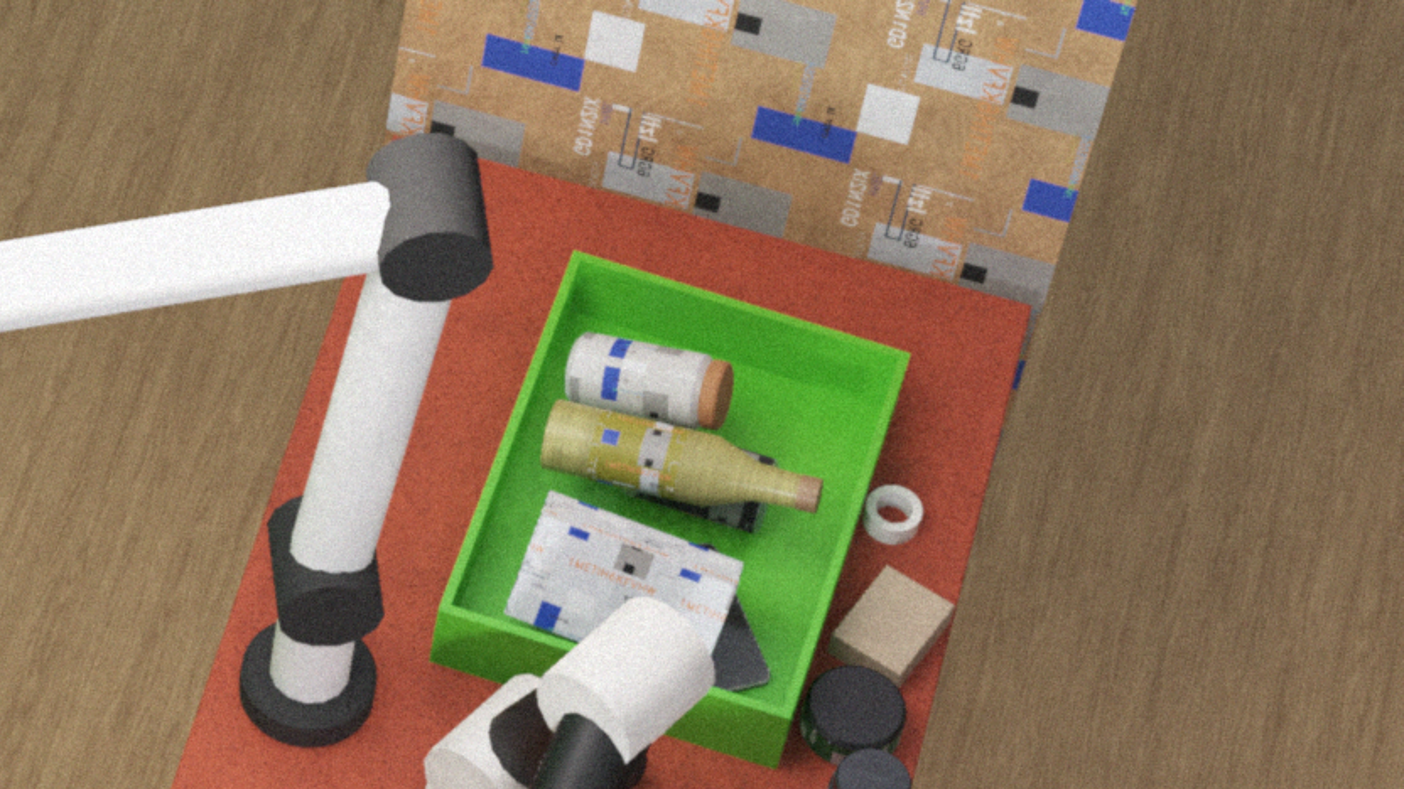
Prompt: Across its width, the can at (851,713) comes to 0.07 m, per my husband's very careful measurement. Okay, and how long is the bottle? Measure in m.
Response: 0.19 m.

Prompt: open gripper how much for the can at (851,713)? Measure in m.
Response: 0.07 m.

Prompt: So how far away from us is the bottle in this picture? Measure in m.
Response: 3.98 m.

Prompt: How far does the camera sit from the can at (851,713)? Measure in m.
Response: 3.96 m.

